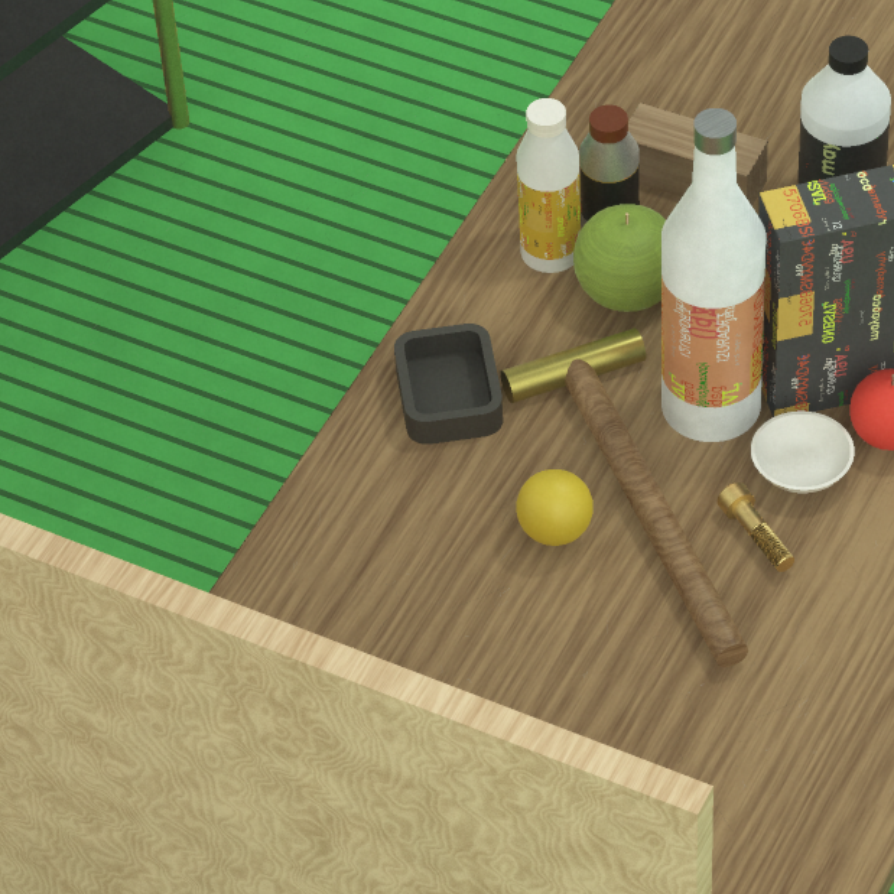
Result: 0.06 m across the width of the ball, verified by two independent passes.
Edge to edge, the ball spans 0.06 m.
